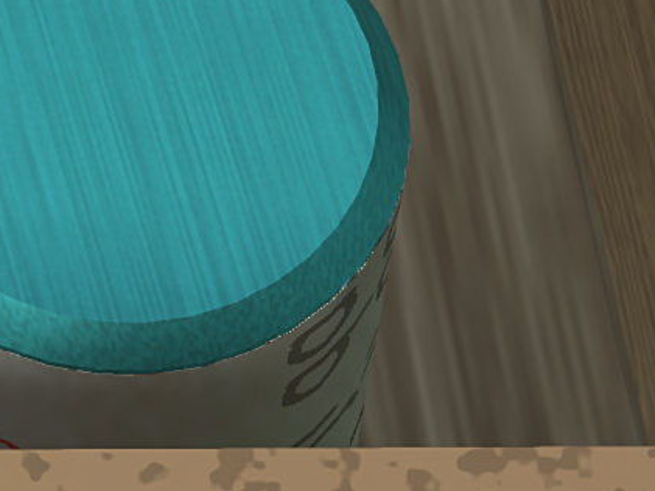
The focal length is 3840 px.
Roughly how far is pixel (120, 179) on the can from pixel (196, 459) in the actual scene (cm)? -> 12.7
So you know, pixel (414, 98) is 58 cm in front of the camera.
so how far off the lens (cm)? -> 58
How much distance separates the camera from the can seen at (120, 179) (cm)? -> 43.1
